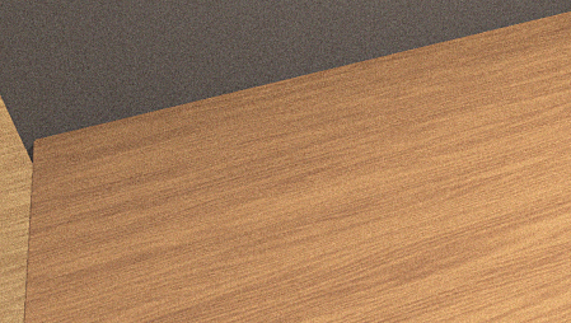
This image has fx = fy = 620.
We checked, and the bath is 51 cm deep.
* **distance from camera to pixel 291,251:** 46 cm
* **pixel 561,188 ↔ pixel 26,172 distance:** 171 cm
